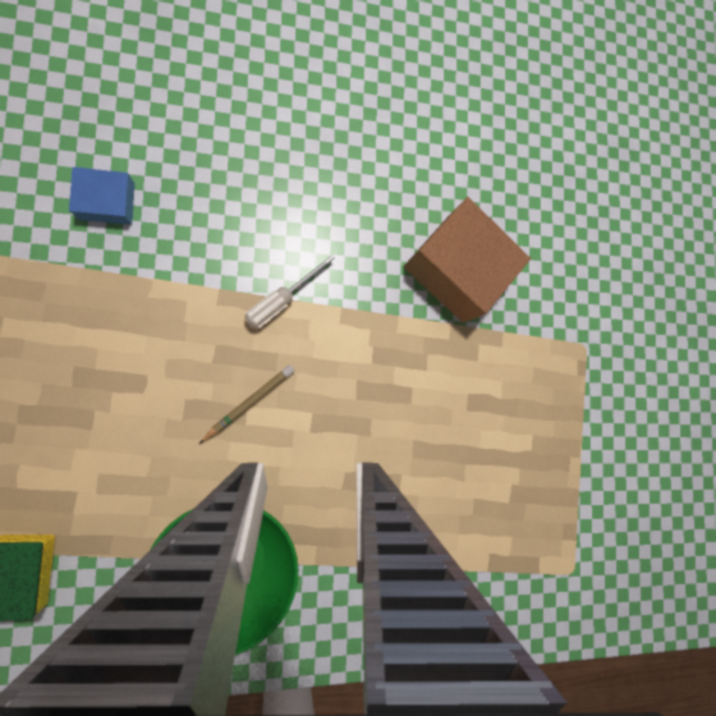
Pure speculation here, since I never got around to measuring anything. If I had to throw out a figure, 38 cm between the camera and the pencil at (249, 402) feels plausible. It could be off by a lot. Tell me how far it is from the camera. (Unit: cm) 39.1 cm
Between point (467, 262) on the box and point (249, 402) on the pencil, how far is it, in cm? 23.7 cm
